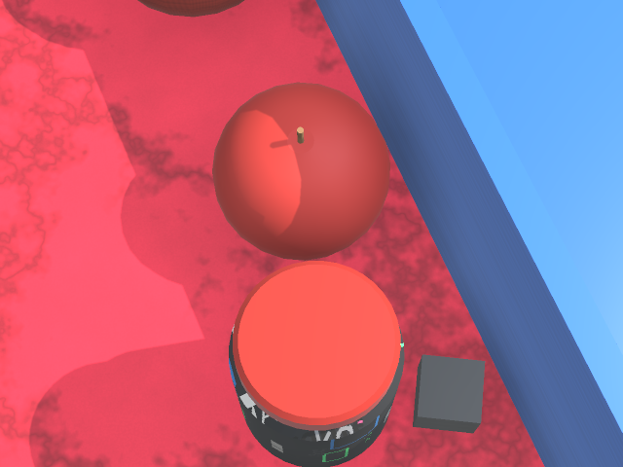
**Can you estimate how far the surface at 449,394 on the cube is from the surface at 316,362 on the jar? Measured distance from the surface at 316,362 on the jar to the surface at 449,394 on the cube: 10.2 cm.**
10.2 cm

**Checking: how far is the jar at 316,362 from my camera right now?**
47.8 cm

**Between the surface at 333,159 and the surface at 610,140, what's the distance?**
16 cm

